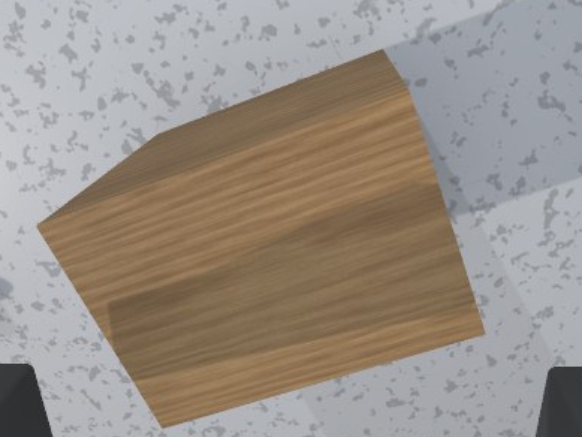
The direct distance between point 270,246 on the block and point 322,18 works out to 8.7 cm.
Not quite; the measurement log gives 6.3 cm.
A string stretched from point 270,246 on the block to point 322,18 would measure 6.3 cm.
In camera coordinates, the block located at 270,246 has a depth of 8.1 cm.
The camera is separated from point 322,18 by 12.1 cm.
